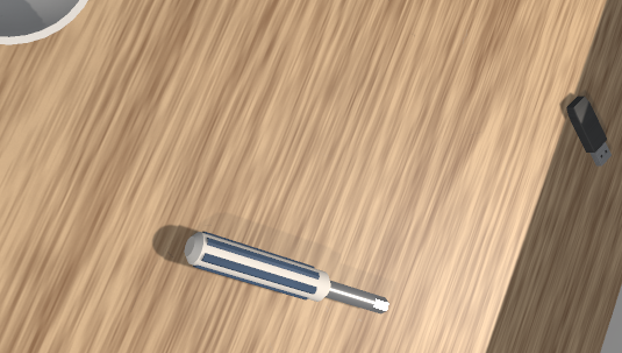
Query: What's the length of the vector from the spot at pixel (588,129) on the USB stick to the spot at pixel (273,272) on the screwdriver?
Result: 24.5 centimeters
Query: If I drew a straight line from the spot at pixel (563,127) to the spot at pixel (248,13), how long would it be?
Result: 23.1 centimeters
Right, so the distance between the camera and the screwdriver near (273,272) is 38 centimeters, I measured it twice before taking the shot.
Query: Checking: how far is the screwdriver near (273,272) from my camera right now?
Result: 38 centimeters
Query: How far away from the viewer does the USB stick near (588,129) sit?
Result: 51 centimeters
